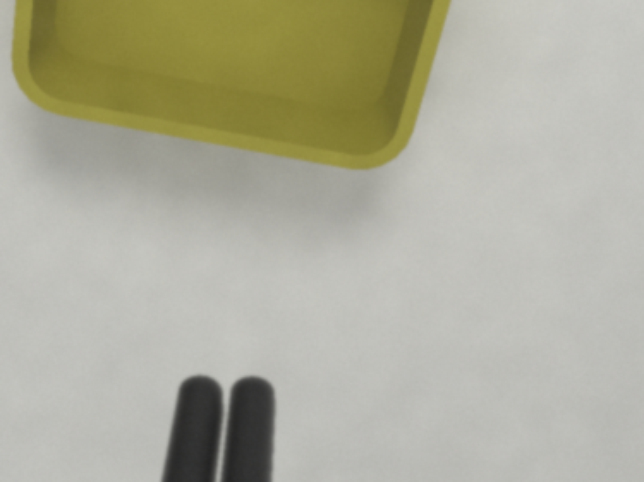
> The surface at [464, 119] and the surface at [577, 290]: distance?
Roughly 10.8 cm.
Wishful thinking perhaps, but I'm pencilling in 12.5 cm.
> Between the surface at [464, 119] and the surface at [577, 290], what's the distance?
Roughly 10.8 cm.
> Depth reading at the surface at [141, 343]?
Roughly 48 cm.
